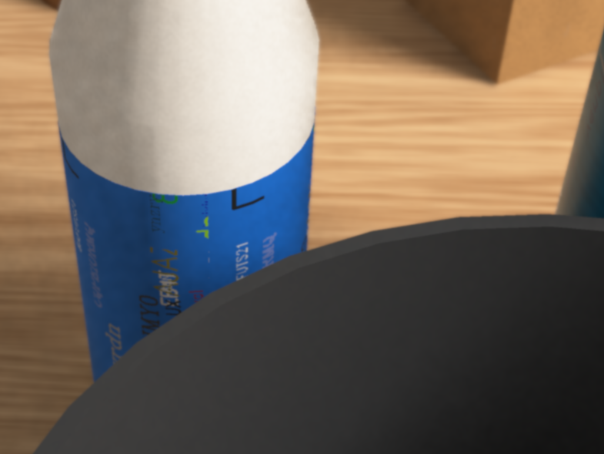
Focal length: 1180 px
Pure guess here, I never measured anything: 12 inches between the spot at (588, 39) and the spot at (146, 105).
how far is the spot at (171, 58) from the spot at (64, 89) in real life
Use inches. 0.9
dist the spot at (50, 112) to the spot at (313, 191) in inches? 3.4
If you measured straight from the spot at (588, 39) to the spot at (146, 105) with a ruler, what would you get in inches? 9.1
